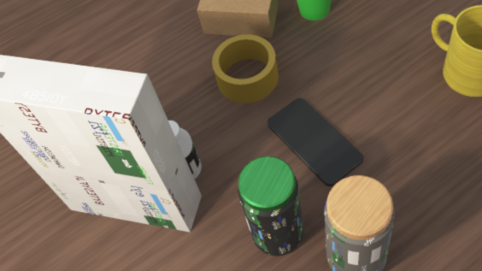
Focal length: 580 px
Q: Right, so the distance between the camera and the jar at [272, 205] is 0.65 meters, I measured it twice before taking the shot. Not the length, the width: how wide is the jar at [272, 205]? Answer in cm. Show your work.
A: Distance ≈ 65.0 cm (given)
Edge pixels: (244, 214), (299, 197)
Span in the image = √((299 − 244)² + (214 − 197)²) = 58 px
Real span = distance × span in the image ÷ focal length = 65.0 × 58 ÷ 580 = 6.5 cm
